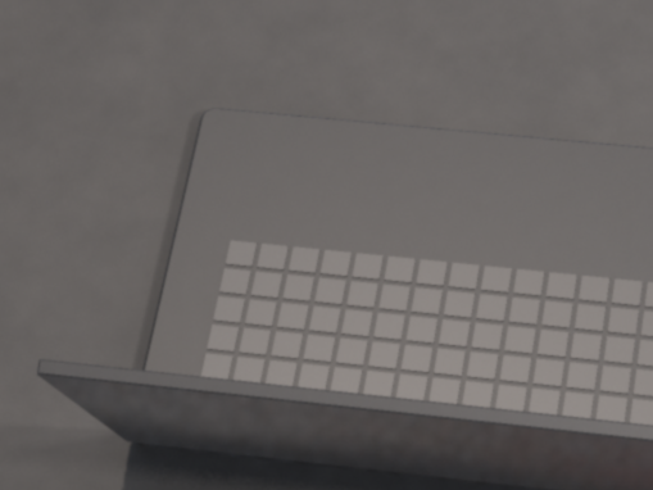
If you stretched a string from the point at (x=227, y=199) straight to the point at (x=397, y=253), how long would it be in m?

0.11

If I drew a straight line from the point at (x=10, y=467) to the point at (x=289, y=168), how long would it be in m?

0.25

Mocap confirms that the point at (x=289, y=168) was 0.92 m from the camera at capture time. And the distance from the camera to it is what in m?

0.92

